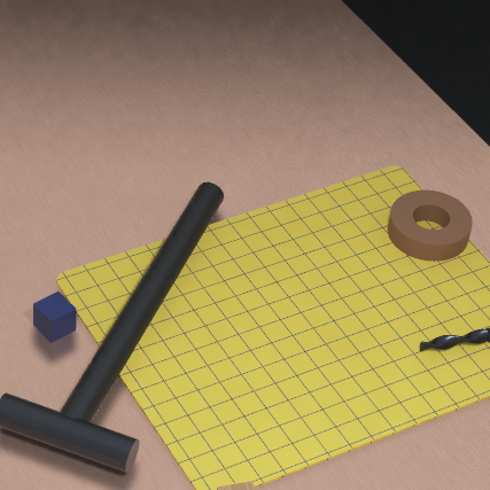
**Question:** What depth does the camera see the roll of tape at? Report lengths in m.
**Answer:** I'd say 1.51 meters.

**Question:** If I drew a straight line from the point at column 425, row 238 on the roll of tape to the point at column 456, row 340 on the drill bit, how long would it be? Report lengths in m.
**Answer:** 0.11 meters

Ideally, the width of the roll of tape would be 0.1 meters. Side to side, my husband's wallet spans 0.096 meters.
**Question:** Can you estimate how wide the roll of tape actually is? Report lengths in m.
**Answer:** Probably around 0.07 meters.

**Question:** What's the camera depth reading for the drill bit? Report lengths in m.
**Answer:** Estimated at 1.44 meters.

